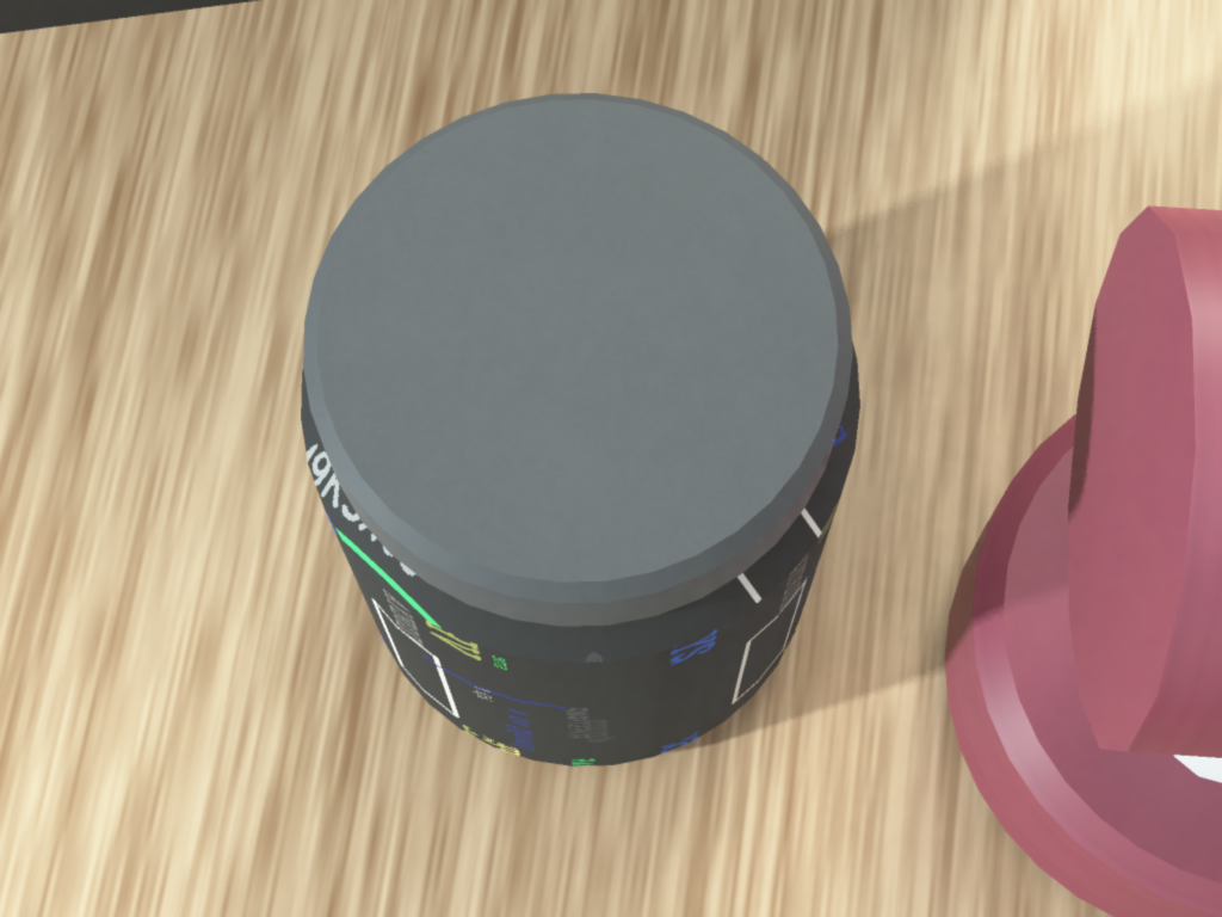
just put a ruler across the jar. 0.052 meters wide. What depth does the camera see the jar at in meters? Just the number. 0.179
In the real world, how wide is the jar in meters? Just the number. 0.052
